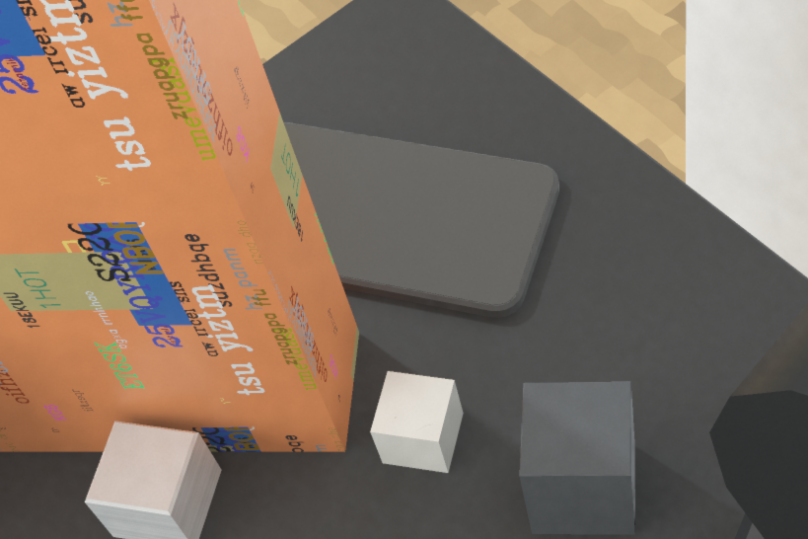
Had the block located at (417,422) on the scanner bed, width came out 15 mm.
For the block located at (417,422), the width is 15 mm.
